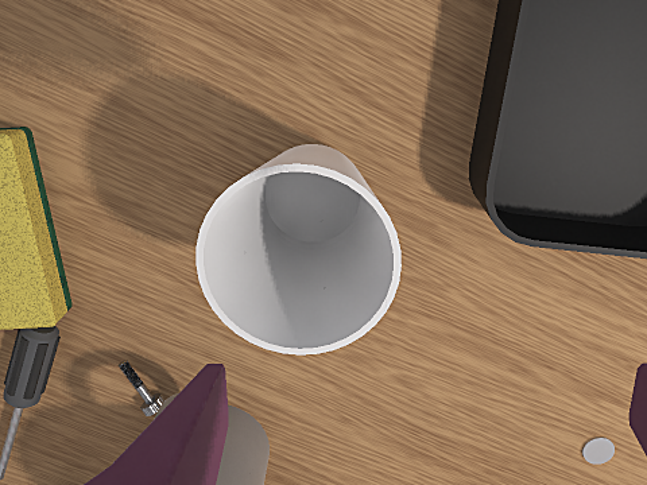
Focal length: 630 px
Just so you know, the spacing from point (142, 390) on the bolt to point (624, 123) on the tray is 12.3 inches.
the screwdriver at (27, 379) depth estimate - 14.7 inches.
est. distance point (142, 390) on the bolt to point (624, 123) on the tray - 12.3 inches.
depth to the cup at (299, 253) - 13.4 inches.
